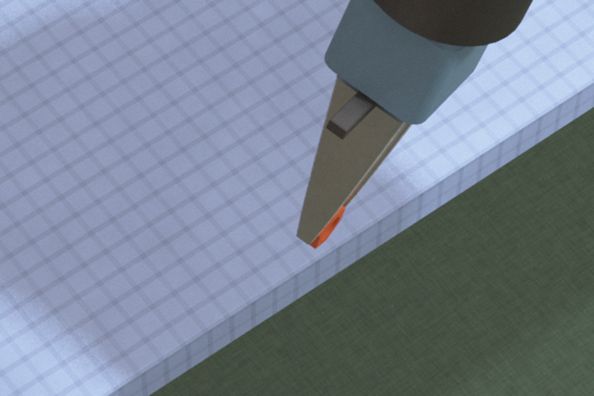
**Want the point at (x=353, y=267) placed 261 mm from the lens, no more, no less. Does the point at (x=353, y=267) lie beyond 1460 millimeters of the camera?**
Yes.

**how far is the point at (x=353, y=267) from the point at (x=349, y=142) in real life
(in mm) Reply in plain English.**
Around 1157 millimeters.

